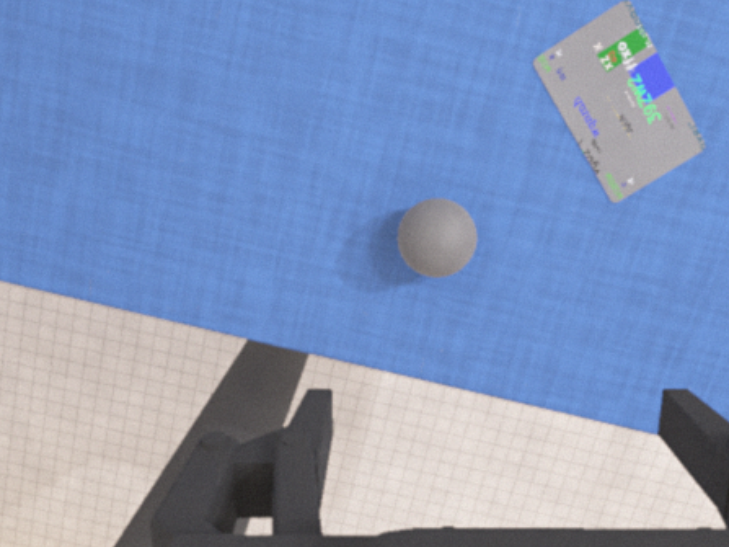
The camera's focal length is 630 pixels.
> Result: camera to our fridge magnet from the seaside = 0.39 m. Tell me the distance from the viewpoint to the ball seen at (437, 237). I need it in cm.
29.7 cm
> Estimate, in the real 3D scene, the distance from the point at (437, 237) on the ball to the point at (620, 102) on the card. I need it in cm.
11.8 cm
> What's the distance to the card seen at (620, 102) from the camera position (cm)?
31.4 cm
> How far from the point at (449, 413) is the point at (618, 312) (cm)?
86 cm
